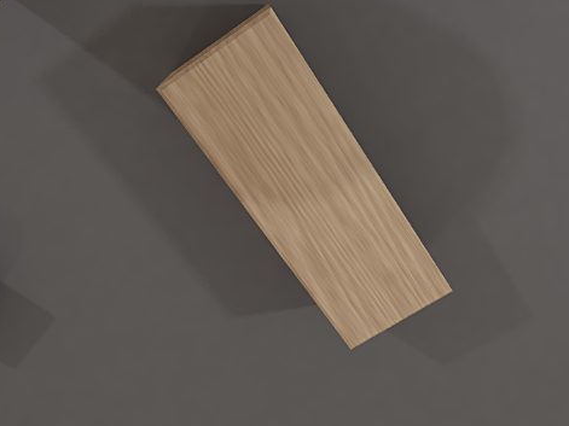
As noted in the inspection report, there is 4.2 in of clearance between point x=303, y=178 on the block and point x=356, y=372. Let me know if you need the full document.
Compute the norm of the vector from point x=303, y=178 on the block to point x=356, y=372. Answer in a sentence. I get 4.2 in.
